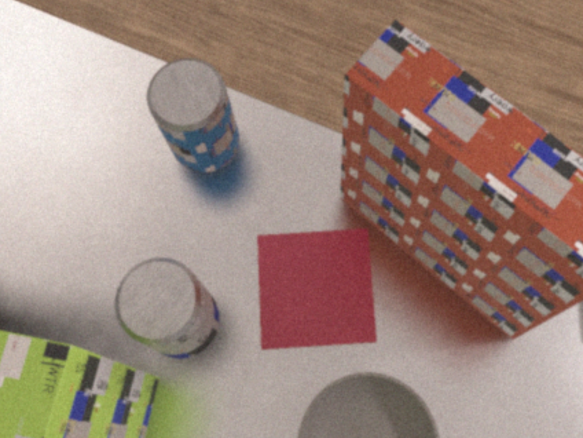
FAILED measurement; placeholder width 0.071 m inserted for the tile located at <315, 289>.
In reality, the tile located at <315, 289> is 0.101 m wide.
